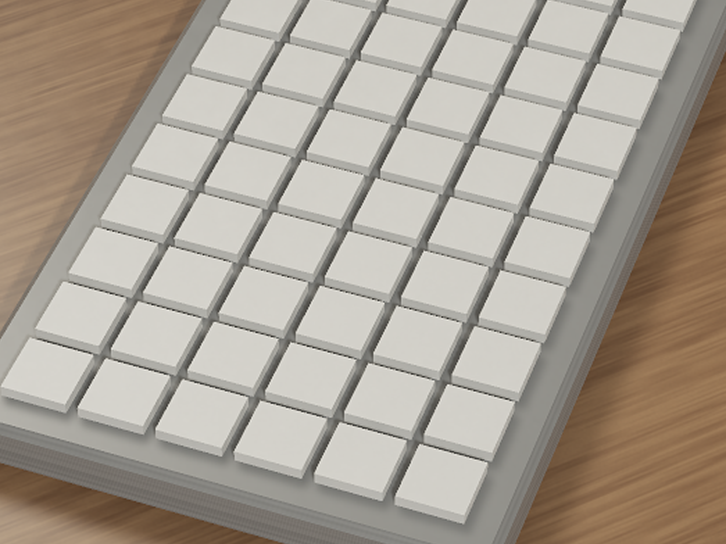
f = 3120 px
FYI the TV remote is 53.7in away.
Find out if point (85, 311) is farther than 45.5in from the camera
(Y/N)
N
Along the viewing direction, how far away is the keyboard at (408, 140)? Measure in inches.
About 30in
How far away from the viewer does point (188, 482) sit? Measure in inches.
About 27.3in
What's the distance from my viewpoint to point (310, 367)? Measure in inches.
About 28in
